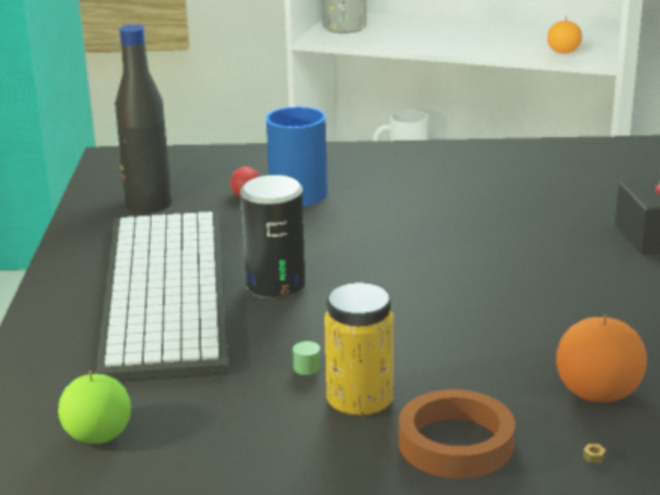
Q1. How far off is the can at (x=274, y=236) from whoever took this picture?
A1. about 132.2 centimetres

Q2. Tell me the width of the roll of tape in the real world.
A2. about 9.9 centimetres

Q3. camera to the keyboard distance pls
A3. about 134.1 centimetres

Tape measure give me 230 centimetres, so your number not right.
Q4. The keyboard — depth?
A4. 230 centimetres

